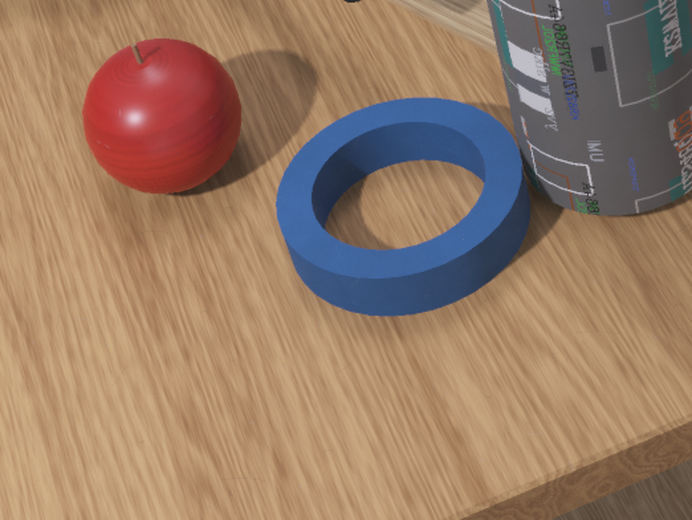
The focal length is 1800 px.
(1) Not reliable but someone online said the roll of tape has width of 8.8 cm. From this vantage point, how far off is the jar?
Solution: About 68.7 cm
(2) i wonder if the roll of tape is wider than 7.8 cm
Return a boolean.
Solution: True
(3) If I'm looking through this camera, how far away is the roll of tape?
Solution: About 73.4 cm
